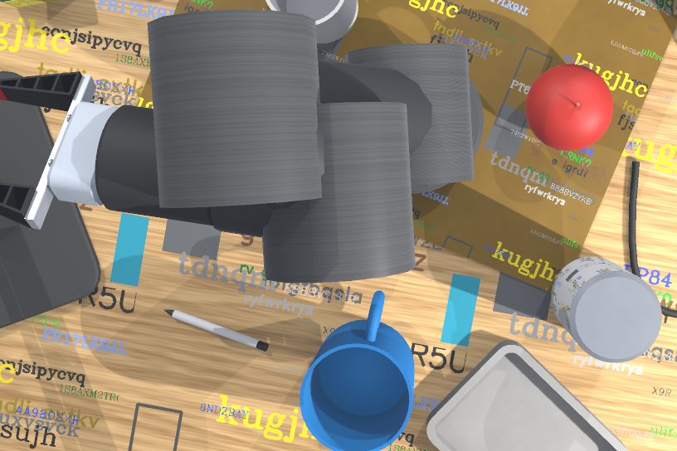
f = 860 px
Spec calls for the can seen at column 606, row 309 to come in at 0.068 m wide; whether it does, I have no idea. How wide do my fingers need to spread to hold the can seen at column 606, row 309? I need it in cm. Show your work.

Distance from the camera ~ 68.6 cm
Opposite edges: (575, 339), (637, 276)
Apparent size = sqrt((637 - 575)**2 + (339 - 276)**2) = 88 px
Physical size = distance from the camera * apparent size / focal length = 68.6 * 88 / 860 = 7.0 cm
